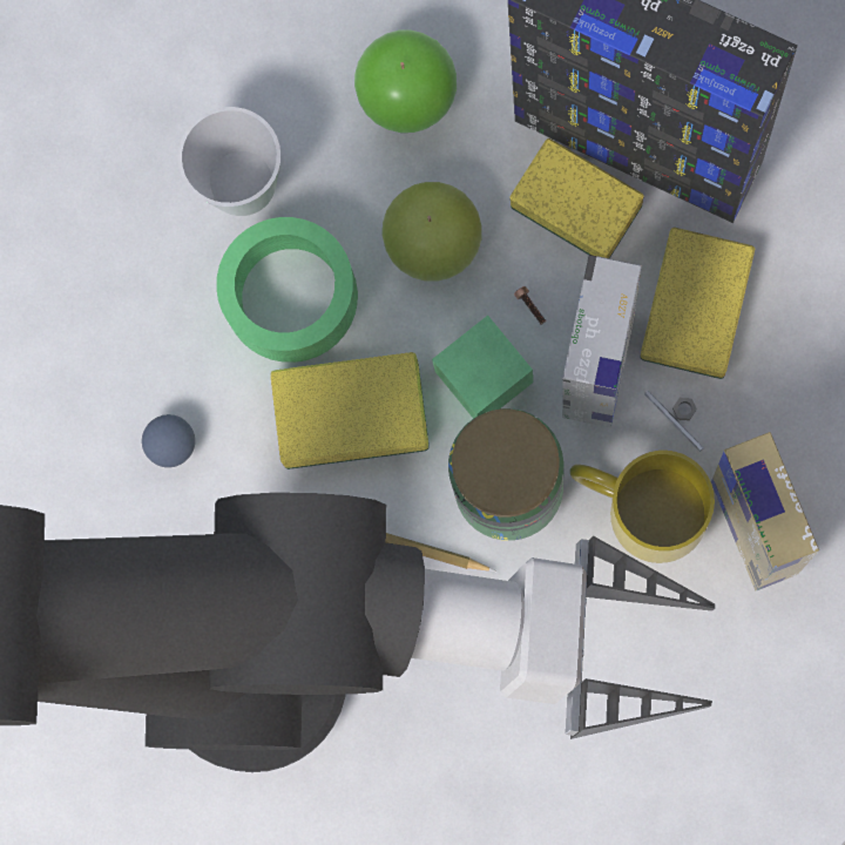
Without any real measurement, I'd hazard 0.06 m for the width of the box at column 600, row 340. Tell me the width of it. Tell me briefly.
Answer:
Close to 0.04 m.
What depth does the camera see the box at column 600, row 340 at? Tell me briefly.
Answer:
Maybe 1.81 m.
